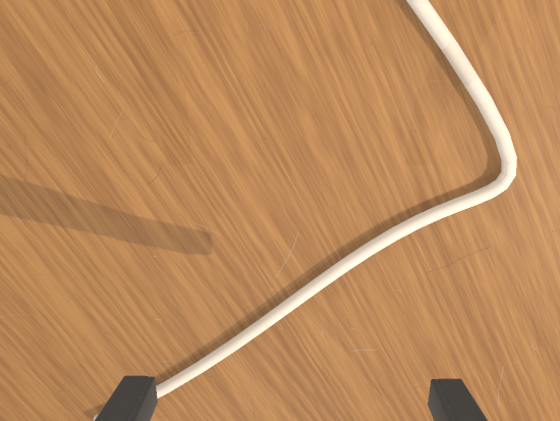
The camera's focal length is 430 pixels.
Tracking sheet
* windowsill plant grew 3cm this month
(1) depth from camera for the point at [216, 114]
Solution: 19cm.
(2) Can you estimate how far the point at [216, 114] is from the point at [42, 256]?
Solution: About 11cm, straight-line.
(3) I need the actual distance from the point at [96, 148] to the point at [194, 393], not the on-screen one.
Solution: I'd say 14cm.
